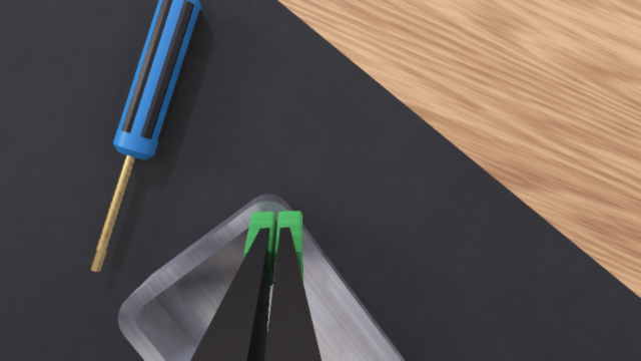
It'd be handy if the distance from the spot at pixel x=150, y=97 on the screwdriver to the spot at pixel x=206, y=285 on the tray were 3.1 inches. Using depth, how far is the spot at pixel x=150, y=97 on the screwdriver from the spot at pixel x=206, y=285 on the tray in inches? ~3.6 inches
